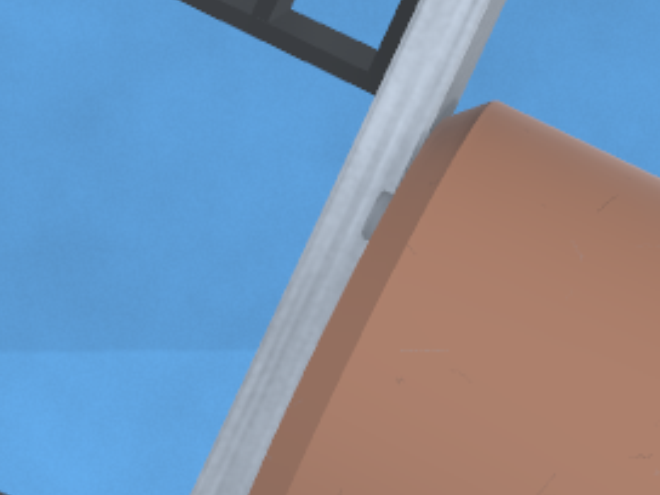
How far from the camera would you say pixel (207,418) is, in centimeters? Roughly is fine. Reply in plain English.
189 cm or so.
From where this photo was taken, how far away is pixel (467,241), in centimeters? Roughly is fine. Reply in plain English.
It's 75 cm away.
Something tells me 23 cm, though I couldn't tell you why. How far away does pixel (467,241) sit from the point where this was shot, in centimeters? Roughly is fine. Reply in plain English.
Approximately 75 cm.
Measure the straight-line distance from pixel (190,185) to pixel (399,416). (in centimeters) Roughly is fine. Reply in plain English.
My estimate is 115 cm.
